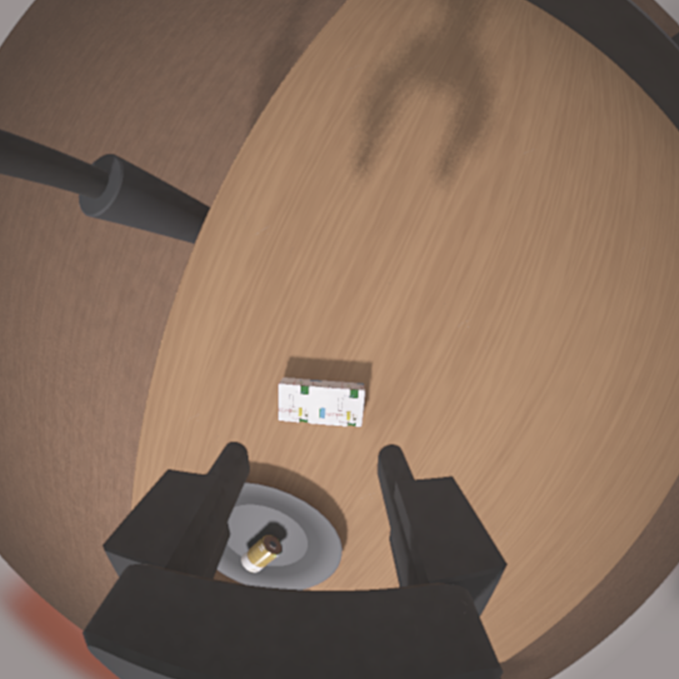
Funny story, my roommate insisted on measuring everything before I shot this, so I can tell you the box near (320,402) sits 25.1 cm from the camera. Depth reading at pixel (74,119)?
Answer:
66.6 cm
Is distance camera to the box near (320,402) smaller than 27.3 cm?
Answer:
yep
